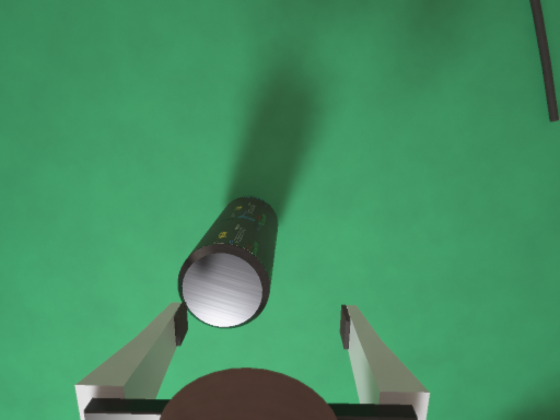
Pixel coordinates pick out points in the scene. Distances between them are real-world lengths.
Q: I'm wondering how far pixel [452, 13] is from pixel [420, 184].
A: About 13.7 centimetres.
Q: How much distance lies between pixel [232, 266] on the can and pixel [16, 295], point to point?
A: About 29.1 centimetres.
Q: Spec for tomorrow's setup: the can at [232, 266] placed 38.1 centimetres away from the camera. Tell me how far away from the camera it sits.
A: About 19.5 centimetres.
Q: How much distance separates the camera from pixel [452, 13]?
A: About 28.1 centimetres.
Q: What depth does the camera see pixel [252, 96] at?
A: About 30.2 centimetres.
